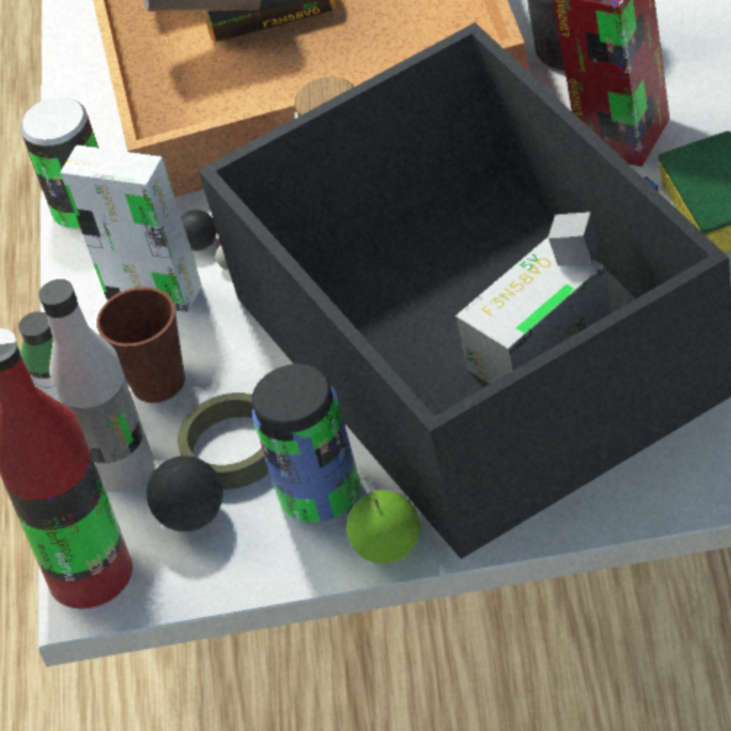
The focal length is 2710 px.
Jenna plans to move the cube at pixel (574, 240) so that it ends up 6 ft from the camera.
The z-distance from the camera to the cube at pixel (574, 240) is 8 ft.
